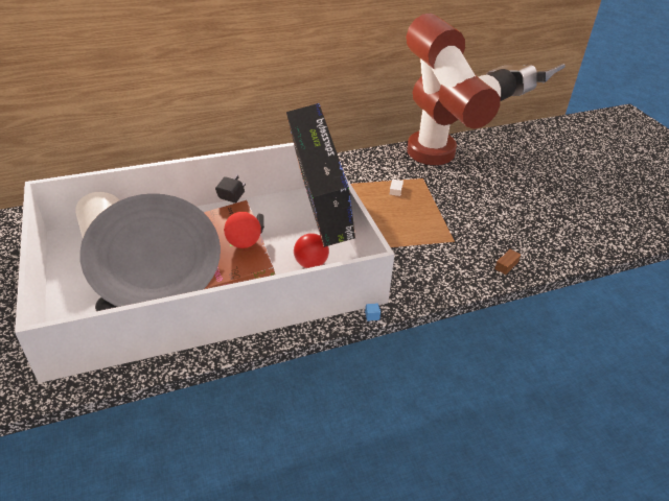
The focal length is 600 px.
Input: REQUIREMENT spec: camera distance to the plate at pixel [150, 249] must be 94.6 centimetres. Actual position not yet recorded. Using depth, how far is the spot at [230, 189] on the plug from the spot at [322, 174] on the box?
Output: roughly 23.7 centimetres
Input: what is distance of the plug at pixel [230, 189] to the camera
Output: roughly 117.2 centimetres
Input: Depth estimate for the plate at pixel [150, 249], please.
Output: roughly 106.4 centimetres
